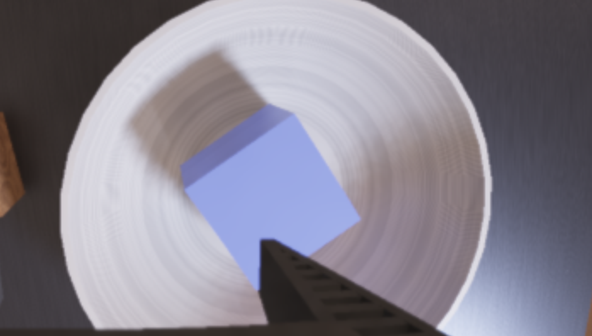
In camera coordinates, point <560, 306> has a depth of 34 cm.
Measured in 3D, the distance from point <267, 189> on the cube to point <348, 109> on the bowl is 7.1 cm.
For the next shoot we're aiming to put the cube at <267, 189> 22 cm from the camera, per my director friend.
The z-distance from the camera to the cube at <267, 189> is 22.2 cm.
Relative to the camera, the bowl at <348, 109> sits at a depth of 27.2 cm.
